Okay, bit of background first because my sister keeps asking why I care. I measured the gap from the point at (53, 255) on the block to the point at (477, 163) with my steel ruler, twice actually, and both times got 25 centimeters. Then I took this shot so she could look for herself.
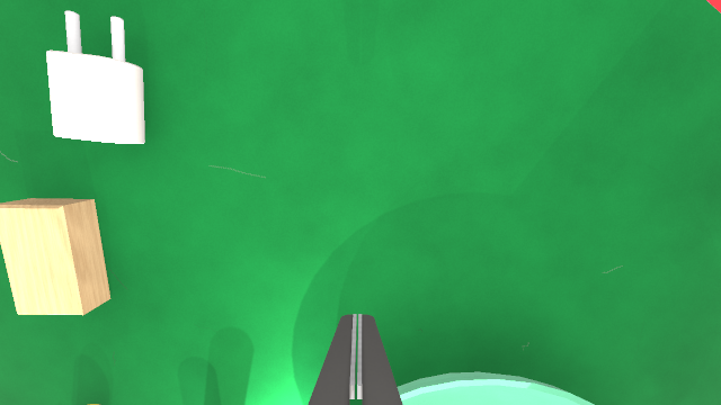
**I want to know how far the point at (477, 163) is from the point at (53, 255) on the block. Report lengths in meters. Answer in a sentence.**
The vector from the point at (53, 255) on the block to the point at (477, 163) has a length of 0.25 m.

